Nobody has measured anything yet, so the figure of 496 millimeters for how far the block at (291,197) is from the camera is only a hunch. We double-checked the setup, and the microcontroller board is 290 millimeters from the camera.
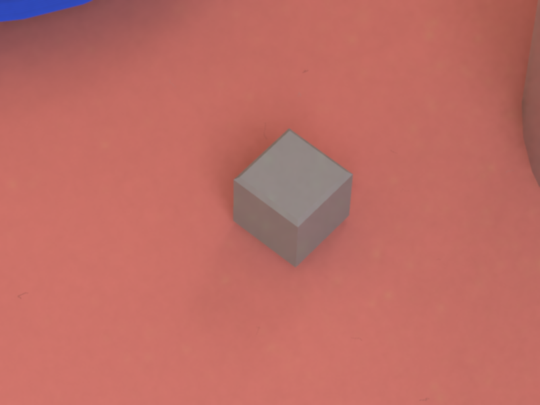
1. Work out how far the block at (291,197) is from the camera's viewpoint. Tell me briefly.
Approximately 653 millimeters.
